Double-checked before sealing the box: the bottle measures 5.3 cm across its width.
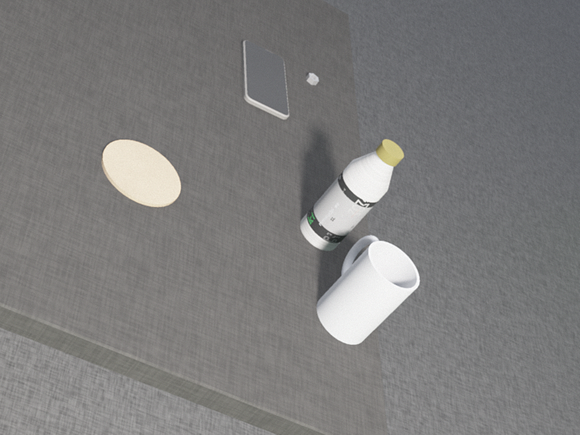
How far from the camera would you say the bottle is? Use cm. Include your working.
Physical span ≈ 5.3 cm, as given
Edge pixels: (336, 178), (370, 208)
Span in the image = √((370 - 336)² + (208 - 178)²) = 45 px
Focal length ≈ 1000 px
Distance = focal length × physical span / span in the image = 1000 × 5.3 / 45 = 117.8 cm
